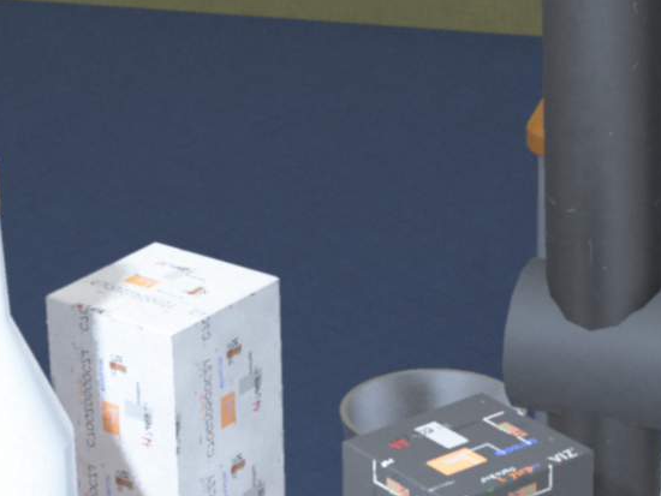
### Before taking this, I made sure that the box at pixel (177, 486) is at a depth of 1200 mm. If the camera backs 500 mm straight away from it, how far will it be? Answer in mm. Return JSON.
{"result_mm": 1700}

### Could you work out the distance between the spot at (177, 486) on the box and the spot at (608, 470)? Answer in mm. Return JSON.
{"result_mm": 201}

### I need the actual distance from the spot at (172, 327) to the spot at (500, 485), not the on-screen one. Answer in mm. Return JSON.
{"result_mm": 168}

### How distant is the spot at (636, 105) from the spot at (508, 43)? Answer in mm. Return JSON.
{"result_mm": 3230}

